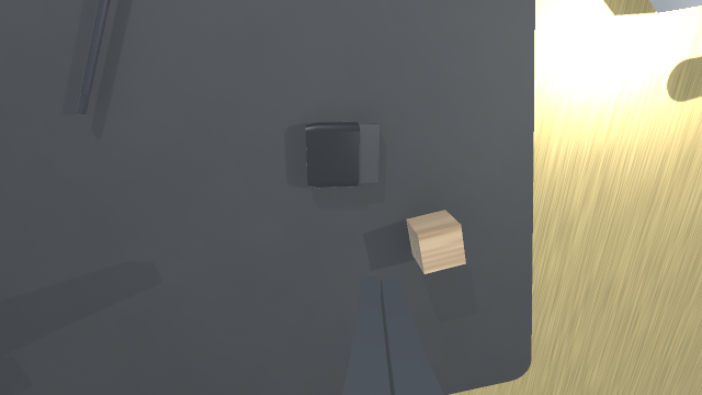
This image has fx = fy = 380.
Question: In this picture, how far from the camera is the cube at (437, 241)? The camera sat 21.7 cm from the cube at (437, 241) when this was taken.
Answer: 21.7 cm.

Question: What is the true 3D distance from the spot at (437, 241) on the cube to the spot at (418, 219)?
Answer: Approximately 2.1 cm.

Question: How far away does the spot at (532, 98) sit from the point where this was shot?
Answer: Approximately 22.4 cm.

